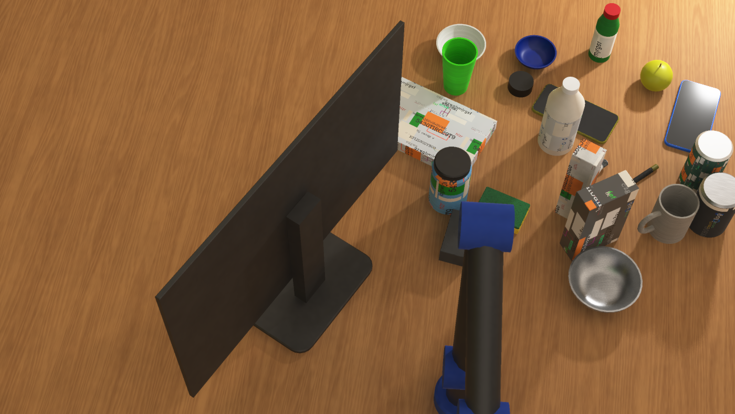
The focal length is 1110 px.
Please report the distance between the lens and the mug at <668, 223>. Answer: The depth of the mug at <668, 223> is 1.92 m.
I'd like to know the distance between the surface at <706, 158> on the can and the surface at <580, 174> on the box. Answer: The straight-line distance between the surface at <706, 158> on the can and the surface at <580, 174> on the box is 0.24 m.
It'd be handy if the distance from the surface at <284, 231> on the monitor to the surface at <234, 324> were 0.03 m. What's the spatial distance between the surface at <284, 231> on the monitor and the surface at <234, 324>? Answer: A string stretched from the surface at <284, 231> on the monitor to the surface at <234, 324> would measure 0.17 m.
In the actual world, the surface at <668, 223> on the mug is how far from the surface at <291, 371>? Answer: Going straight from the surface at <668, 223> on the mug to the surface at <291, 371> covers 0.7 m.
